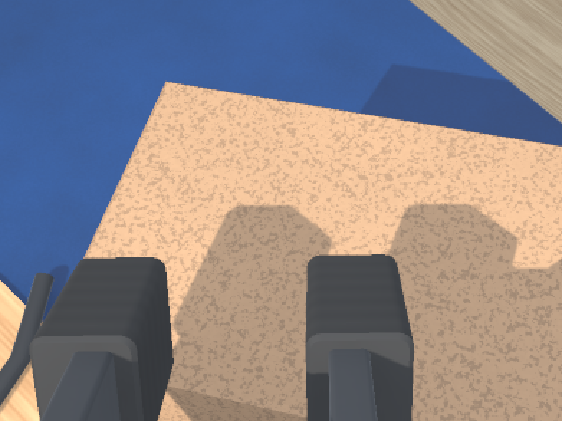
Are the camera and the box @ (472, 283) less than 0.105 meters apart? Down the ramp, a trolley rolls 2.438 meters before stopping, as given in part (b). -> nope
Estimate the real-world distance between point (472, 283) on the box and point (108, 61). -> around 0.2 meters
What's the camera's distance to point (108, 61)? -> around 0.291 meters
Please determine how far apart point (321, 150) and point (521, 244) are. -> around 0.037 meters
